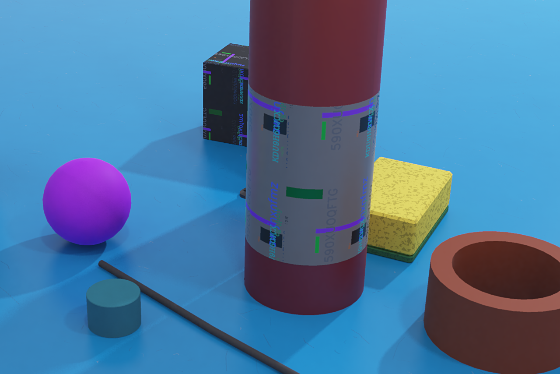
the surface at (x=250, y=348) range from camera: 0.653 m
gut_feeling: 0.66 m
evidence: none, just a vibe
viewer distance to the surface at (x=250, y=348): 0.653 m
